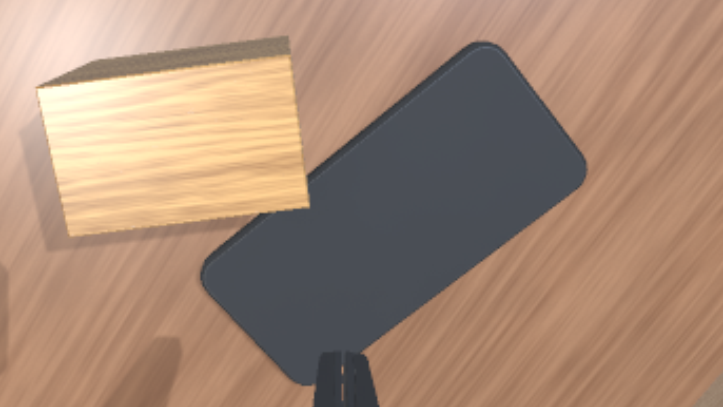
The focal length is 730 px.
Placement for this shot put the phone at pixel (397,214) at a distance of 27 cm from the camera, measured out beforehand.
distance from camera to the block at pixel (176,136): 19.6 cm
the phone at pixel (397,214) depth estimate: 27 cm
